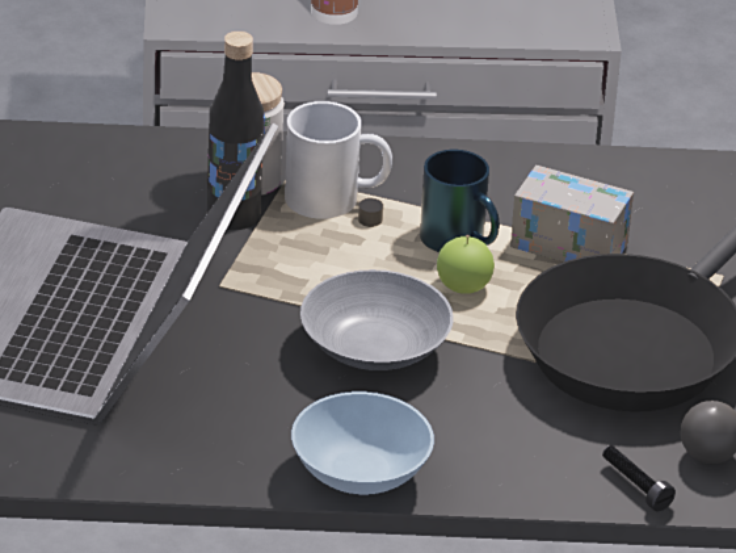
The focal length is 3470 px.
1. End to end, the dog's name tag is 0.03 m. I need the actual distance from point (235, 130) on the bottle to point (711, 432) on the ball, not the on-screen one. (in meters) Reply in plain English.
The 3D distance between point (235, 130) on the bottle and point (711, 432) on the ball comes to 0.63 m.
